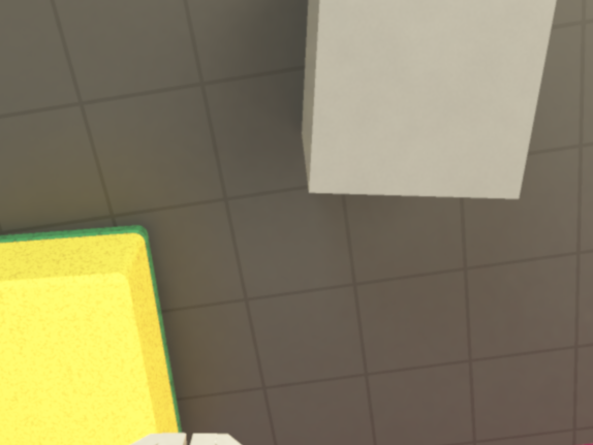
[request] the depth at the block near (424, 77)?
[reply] 0.18 metres
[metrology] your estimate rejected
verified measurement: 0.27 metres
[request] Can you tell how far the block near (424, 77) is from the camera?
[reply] 0.27 metres
